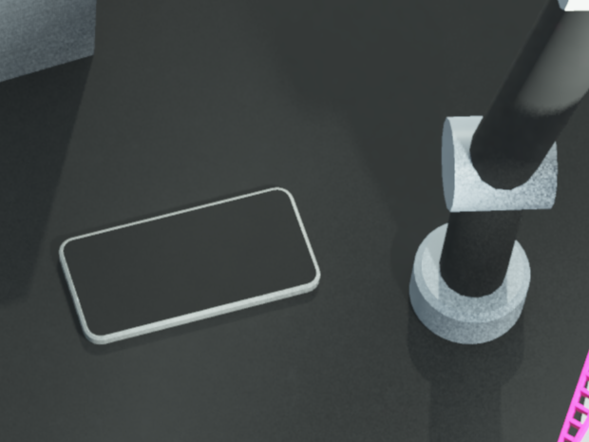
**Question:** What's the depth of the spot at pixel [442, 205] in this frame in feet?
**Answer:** 7 ft

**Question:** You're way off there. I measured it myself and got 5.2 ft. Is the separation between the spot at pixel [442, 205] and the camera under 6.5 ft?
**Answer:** Yep

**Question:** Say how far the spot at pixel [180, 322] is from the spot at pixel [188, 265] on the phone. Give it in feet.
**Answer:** 0.1 ft

